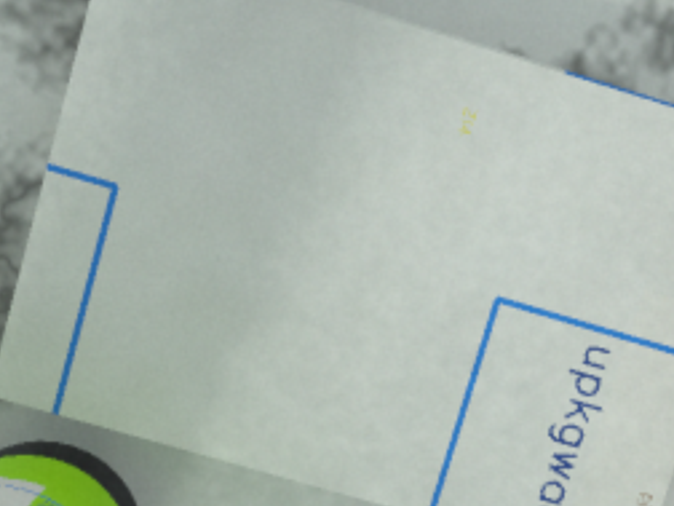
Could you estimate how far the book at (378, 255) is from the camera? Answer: 0.301 metres
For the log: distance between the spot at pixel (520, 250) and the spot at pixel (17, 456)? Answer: 0.145 metres
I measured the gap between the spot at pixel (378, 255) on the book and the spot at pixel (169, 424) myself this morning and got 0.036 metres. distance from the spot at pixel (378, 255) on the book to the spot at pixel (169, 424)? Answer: 0.036 metres
